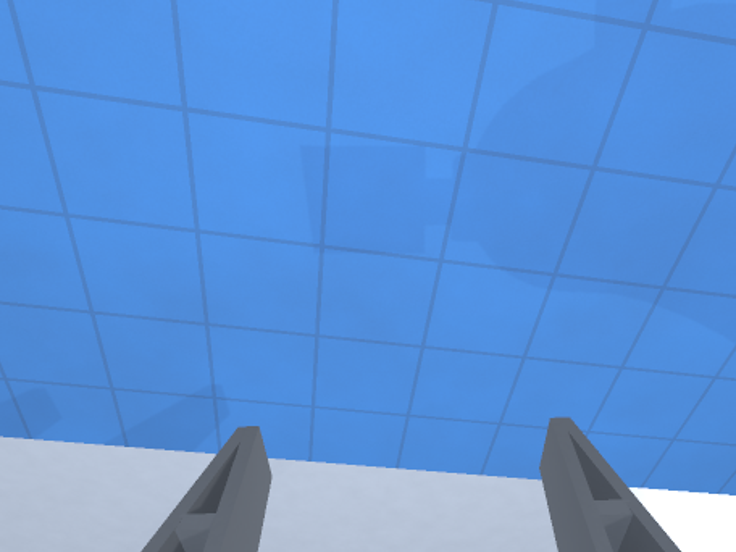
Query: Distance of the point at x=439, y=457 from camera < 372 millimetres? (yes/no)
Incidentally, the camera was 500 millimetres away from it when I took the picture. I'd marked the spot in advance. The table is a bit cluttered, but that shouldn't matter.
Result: No.
